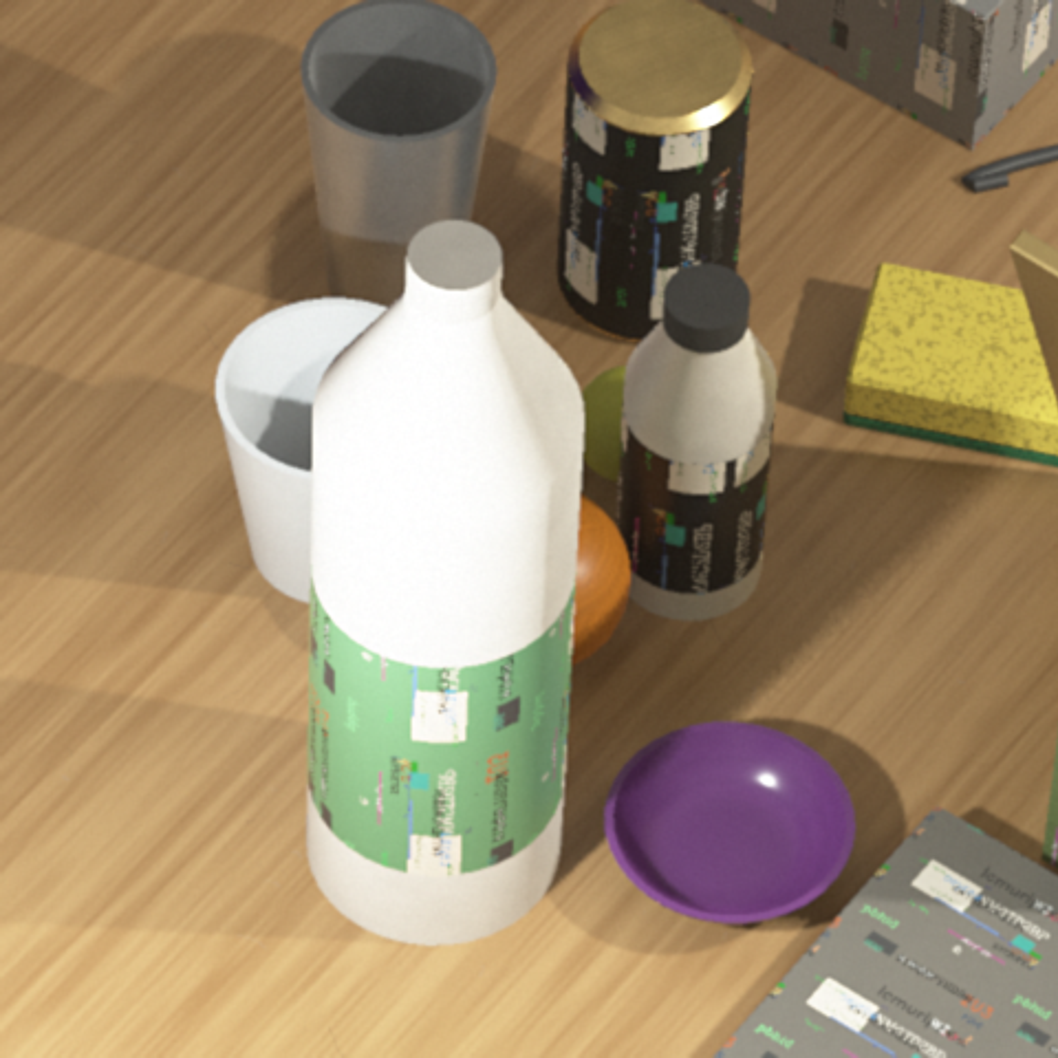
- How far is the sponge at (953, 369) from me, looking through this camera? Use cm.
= 297
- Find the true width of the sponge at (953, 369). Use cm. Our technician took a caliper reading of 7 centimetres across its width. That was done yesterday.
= 7
